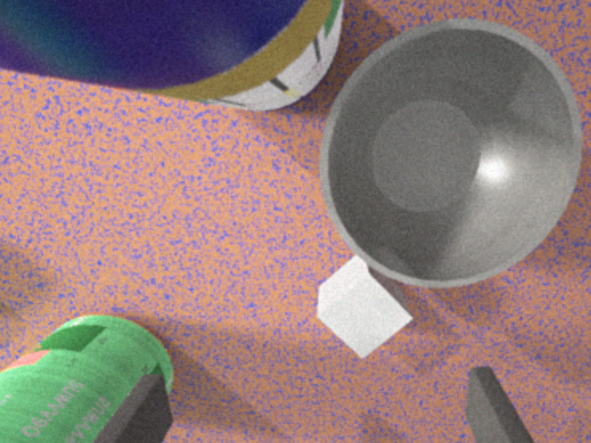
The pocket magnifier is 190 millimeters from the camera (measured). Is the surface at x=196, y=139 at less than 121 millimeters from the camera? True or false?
false
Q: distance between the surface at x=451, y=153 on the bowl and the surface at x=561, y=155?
about 45 millimeters
